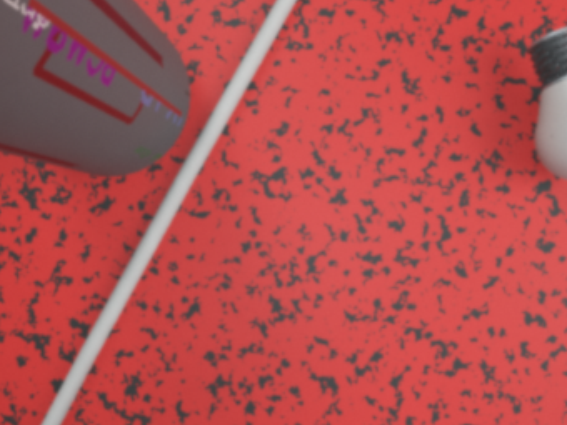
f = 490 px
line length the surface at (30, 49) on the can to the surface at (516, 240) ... 139 mm
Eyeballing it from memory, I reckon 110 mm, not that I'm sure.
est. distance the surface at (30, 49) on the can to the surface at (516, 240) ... 139 mm
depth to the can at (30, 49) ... 90 mm
